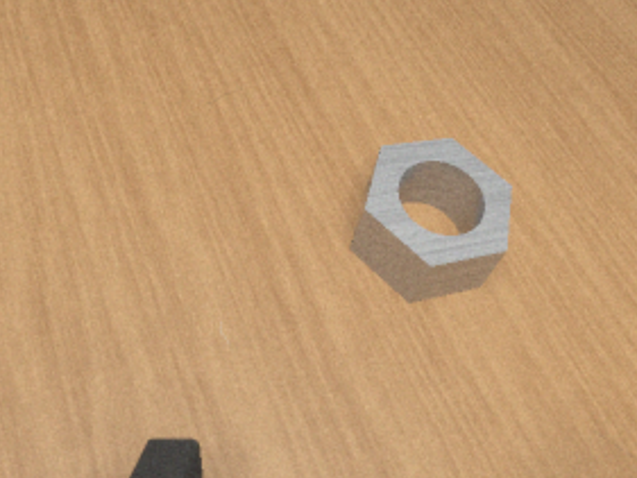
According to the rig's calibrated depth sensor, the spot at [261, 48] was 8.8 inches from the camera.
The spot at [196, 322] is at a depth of 6.7 inches.
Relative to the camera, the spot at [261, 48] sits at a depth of 8.8 inches.
